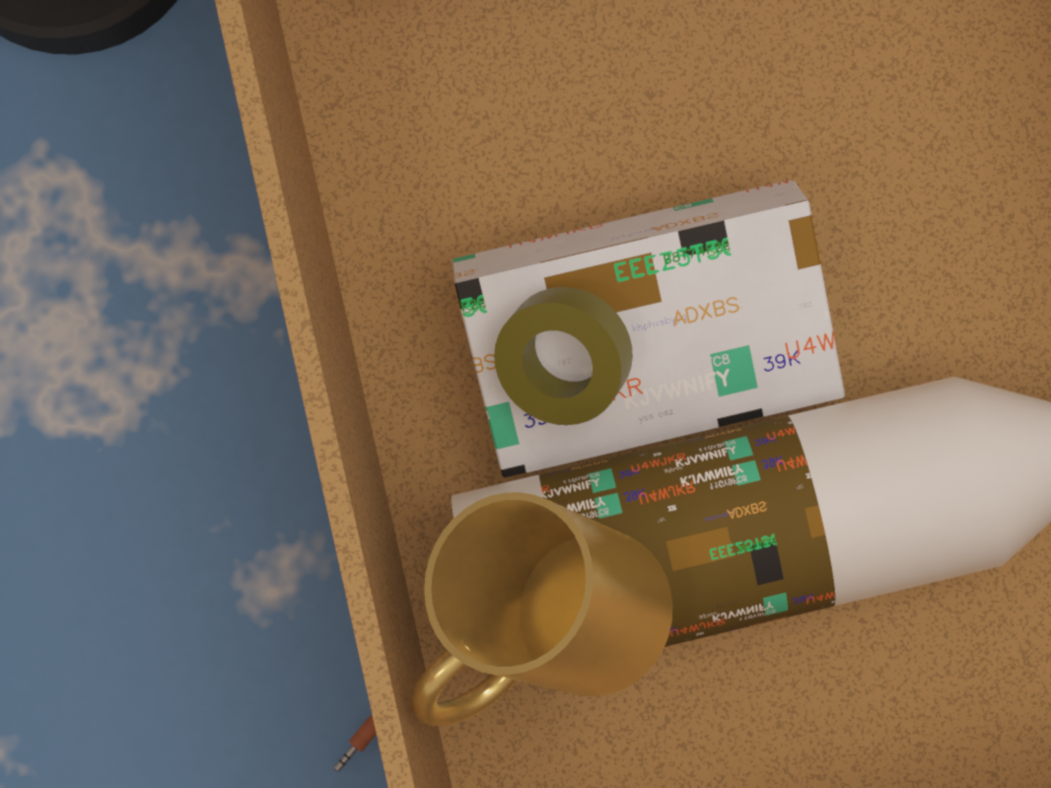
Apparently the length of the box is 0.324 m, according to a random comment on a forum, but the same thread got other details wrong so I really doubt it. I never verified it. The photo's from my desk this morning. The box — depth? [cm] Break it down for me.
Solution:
True span ≈ 16.1 cm
Edge pixels: (475, 369), (824, 287)
Span in pixels = √((824 − 475)² + (369 − 287)²) = 359 px
Focal length ≈ 2230 px
Distance from the camera = focal length × true span / span in pixels = 2230 × 16.1 / 359 = 100.0 cm
